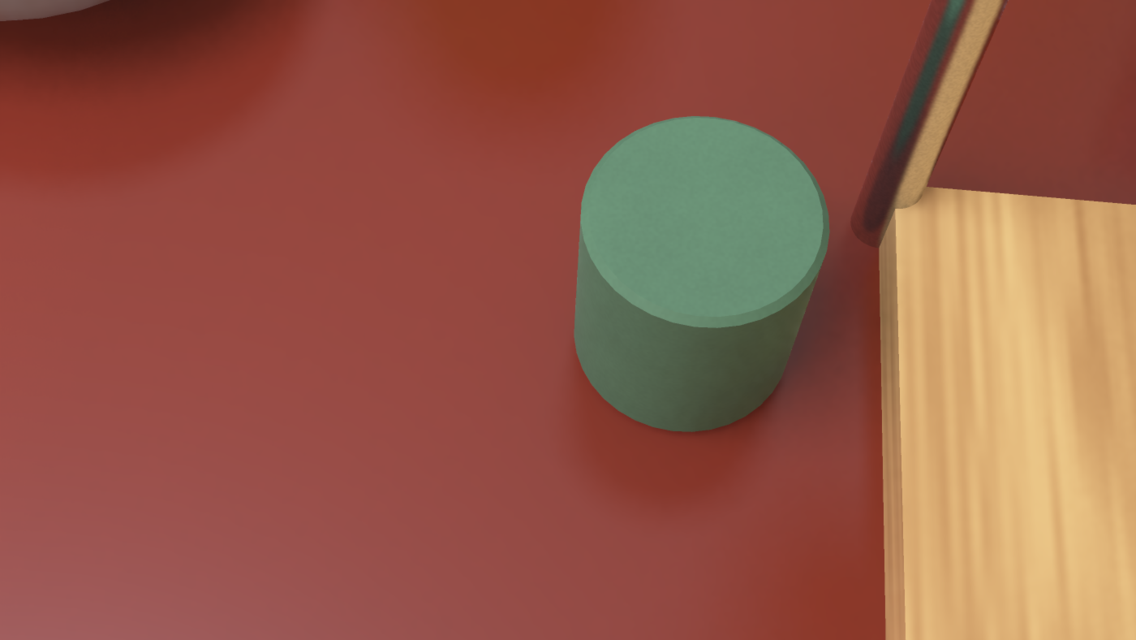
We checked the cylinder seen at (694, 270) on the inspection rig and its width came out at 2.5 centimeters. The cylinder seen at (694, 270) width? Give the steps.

True span = 2.5 cm, as given
So the width is 2.5 cm.
